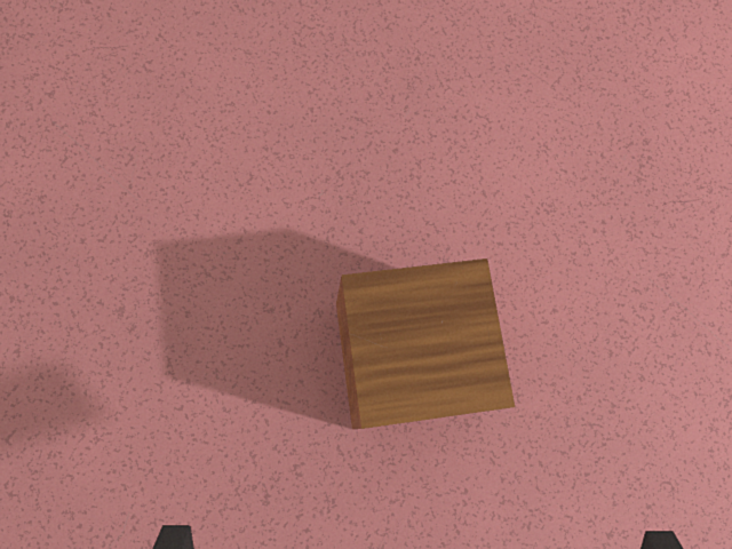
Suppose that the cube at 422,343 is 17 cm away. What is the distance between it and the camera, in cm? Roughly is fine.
17 cm
